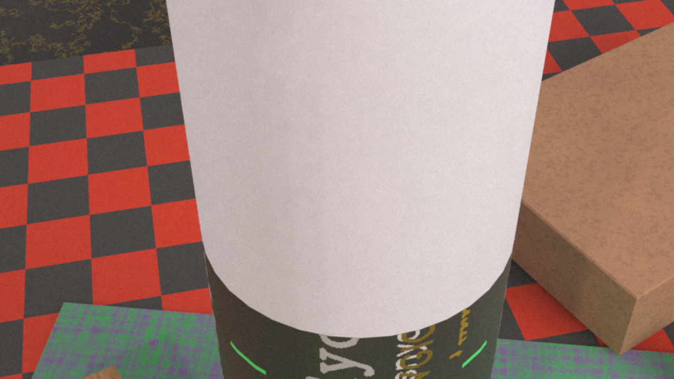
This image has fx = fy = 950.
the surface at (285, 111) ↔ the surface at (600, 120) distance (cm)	32.4
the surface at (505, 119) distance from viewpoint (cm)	20.4
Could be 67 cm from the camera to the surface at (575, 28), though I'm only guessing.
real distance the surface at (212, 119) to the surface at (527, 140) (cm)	7.4
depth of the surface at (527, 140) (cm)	22.4
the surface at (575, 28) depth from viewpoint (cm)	61.8
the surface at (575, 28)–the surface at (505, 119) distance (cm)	44
